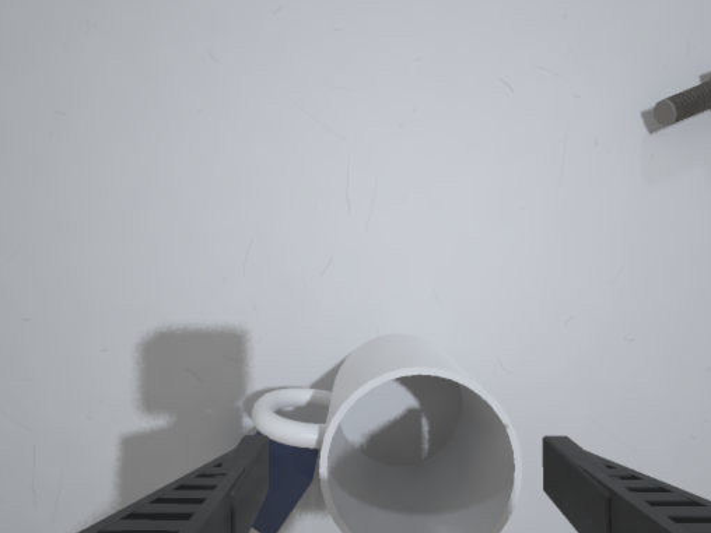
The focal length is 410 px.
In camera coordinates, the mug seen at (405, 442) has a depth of 248 millimetres.
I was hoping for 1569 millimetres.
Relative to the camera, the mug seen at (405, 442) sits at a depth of 248 millimetres.
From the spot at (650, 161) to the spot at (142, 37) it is 321 millimetres.
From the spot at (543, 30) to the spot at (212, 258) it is 247 millimetres.
